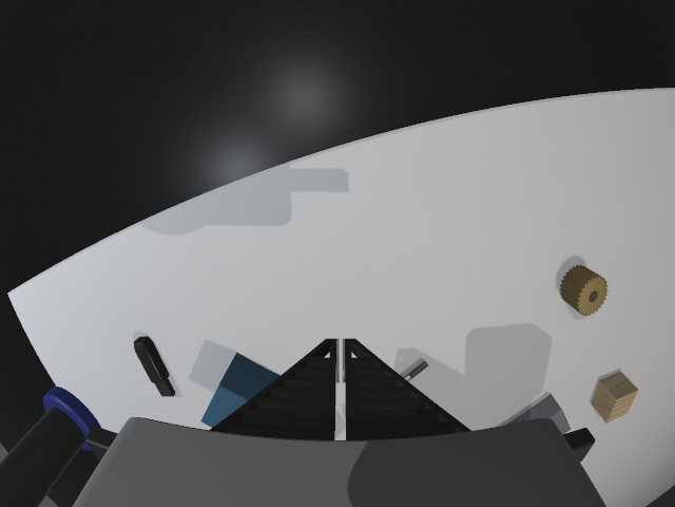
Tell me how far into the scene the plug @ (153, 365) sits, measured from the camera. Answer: About 209mm
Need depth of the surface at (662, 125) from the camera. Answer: About 144mm
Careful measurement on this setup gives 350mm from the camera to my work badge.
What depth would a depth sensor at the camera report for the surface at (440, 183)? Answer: About 173mm
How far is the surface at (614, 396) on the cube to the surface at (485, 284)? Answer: About 182mm
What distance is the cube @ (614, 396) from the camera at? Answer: About 187mm
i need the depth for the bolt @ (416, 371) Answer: About 205mm
